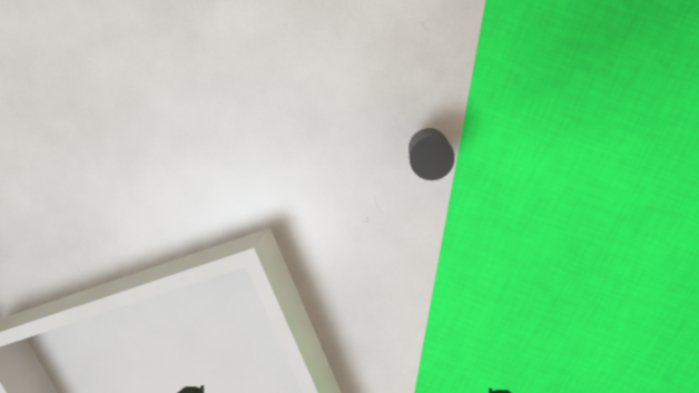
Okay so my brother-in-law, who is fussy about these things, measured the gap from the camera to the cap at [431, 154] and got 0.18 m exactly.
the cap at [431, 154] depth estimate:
0.18 m
